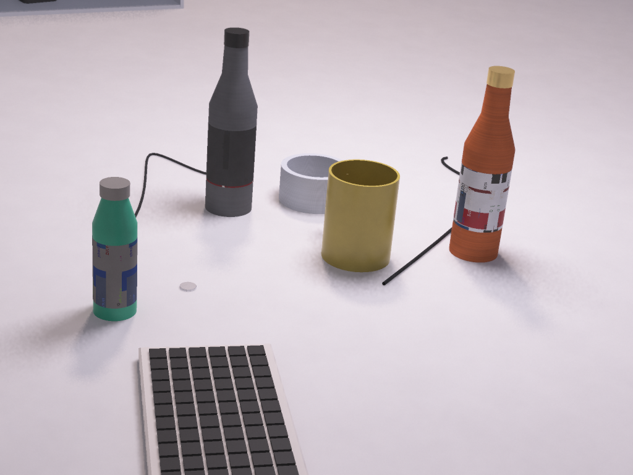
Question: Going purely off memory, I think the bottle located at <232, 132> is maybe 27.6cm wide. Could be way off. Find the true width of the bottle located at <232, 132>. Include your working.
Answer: Distance from the camera ~ 133.5 cm
Opposite edges: (208, 120), (256, 123)
Size in the image = sqrt((256 - 208)**2 + (123 - 120)**2) = 48 px
Focal length ~ 1090 px
True size = distance from the camera * size in the image / focal length = 133.5 * 48 / 1090 = 5.9 cm
